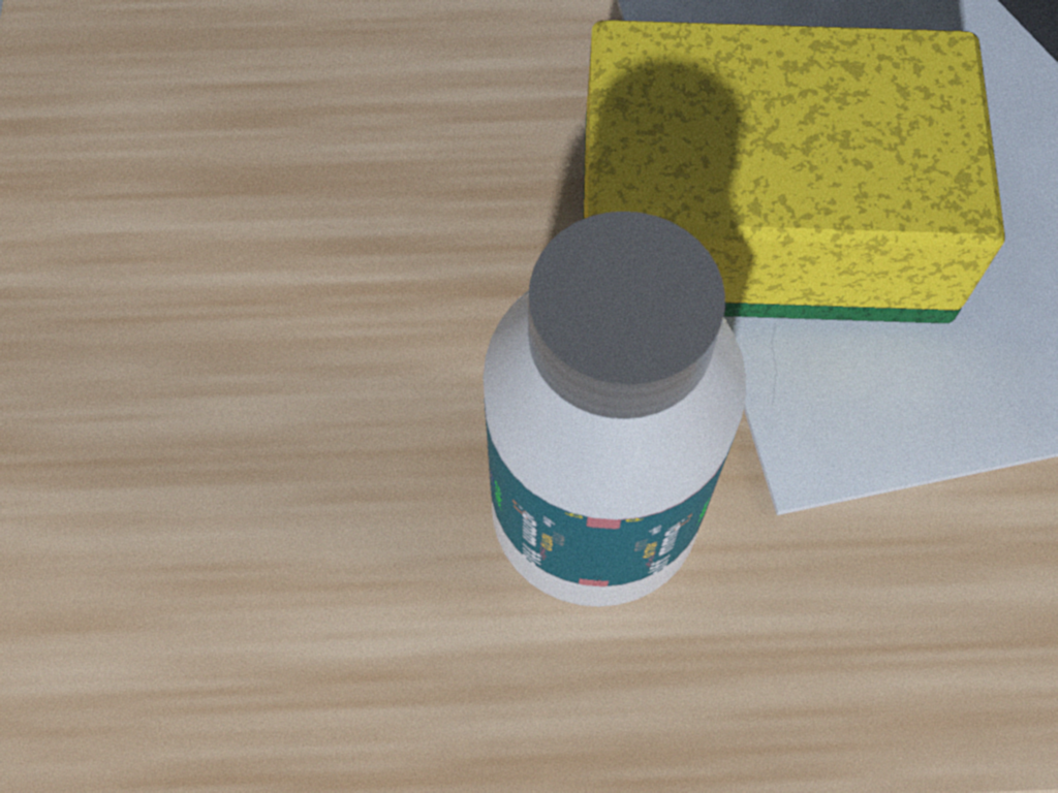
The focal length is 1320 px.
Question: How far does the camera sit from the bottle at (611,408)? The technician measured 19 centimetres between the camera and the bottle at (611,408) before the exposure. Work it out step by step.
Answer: Distance: about 19.0 cm, as given
Answer: 19.0 cm
